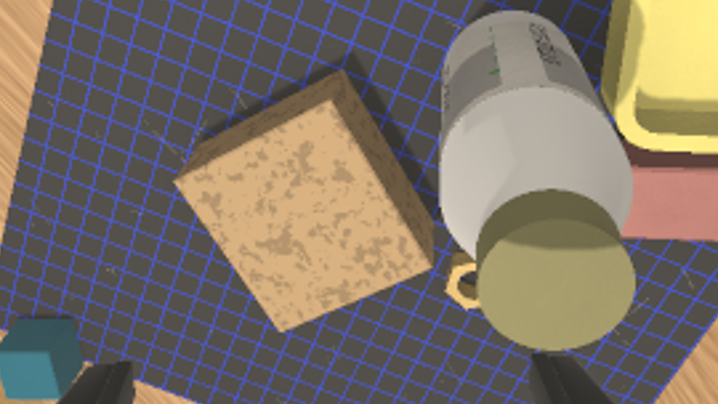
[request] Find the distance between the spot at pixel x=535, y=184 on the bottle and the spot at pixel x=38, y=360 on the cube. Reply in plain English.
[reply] The Euclidean distance from the spot at pixel x=535, y=184 on the bottle to the spot at pixel x=38, y=360 on the cube measures 238 mm.
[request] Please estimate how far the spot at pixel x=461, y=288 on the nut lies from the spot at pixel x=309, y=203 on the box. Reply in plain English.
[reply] Taking depth into account, the spot at pixel x=461, y=288 on the nut and the spot at pixel x=309, y=203 on the box are 77 mm apart.
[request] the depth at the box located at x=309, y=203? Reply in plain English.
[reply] The range from the camera to the box located at x=309, y=203 is 267 mm.
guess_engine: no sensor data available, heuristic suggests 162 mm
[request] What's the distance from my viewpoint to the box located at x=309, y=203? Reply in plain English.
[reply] The distance from the camera to the box located at x=309, y=203 is 267 mm.
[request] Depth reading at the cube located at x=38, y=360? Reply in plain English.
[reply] The camera is separated from the cube located at x=38, y=360 by 323 mm.
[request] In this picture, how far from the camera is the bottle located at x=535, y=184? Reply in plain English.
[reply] The bottle located at x=535, y=184 has a depth from the camera of 167 mm.
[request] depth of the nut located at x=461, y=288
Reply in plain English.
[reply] Relative to the camera, the nut located at x=461, y=288 sits at a depth of 310 mm.
